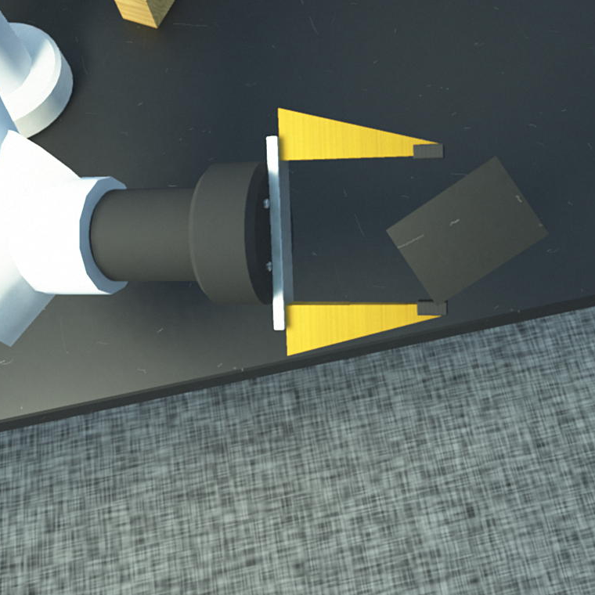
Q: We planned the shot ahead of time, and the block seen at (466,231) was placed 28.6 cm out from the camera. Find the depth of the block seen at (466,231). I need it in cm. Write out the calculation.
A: Distance ~ 28.6 cm (from the question)
There's nothing to calculate: the depth is 28.6 cm.
